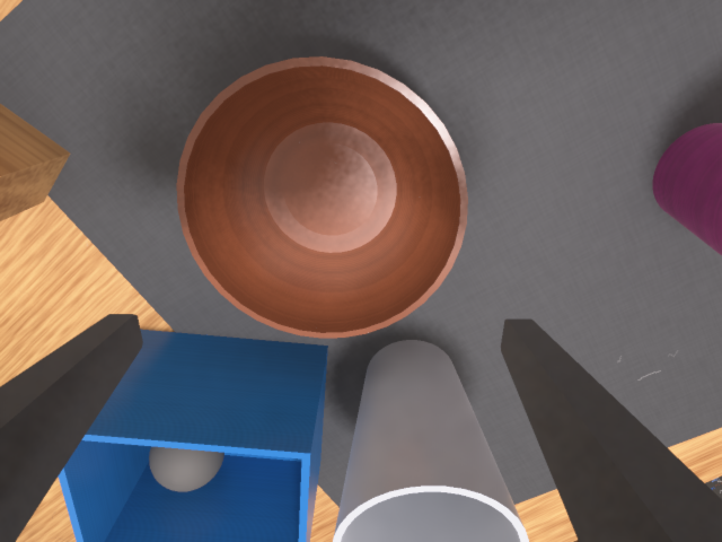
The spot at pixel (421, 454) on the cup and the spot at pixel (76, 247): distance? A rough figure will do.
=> The straight-line distance between the spot at pixel (421, 454) on the cup and the spot at pixel (76, 247) is 8 in.
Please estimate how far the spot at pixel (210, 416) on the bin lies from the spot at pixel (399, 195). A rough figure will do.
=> The direct distance between the spot at pixel (210, 416) on the bin and the spot at pixel (399, 195) works out to 5 in.
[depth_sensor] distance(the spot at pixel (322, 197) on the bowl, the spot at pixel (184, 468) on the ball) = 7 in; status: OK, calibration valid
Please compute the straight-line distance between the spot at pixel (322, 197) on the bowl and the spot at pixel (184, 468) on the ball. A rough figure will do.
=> From the spot at pixel (322, 197) on the bowl to the spot at pixel (184, 468) on the ball it is 7 in.
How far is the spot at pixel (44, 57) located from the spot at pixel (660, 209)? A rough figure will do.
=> Measured in 3D, the distance from the spot at pixel (44, 57) to the spot at pixel (660, 209) is 12 in.
